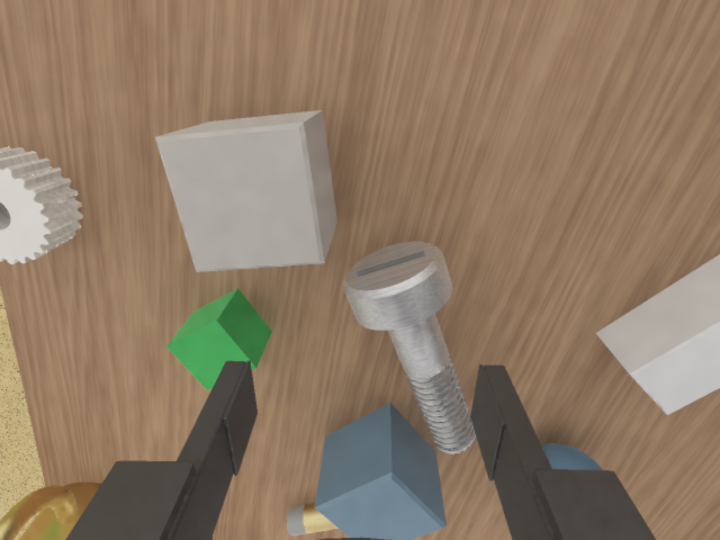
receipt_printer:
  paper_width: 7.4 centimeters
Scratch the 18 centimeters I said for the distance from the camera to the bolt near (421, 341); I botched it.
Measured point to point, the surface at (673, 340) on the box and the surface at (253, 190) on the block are 15.6 centimeters apart.
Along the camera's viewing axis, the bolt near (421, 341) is 14.8 centimeters out.
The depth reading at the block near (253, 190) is 11.3 centimeters.
